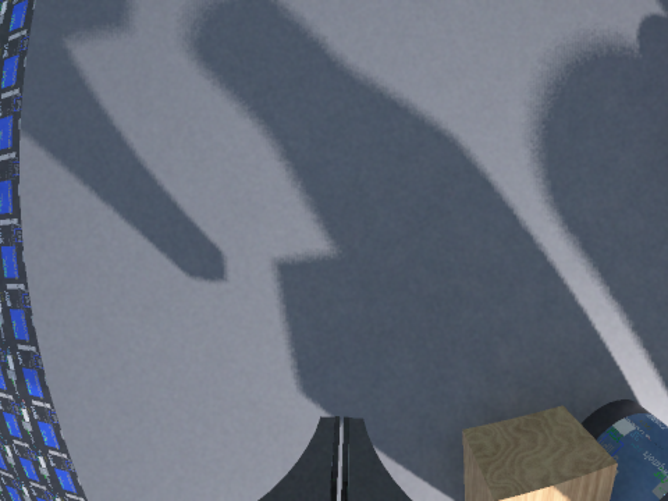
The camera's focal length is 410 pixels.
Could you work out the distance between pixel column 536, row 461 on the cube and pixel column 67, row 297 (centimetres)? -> 20.2 centimetres
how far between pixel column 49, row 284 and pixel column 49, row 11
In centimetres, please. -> 12.9 centimetres
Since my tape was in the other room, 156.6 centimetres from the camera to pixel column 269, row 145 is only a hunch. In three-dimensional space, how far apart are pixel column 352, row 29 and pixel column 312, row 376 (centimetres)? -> 13.2 centimetres
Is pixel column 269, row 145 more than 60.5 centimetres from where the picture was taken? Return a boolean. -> false
